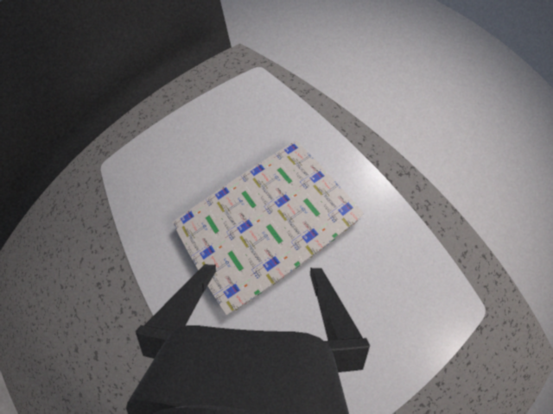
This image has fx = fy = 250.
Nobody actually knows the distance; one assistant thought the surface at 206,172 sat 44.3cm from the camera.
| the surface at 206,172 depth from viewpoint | 39cm |
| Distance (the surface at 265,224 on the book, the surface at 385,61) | 199.8cm |
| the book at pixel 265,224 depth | 32.7cm |
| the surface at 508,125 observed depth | 134.5cm |
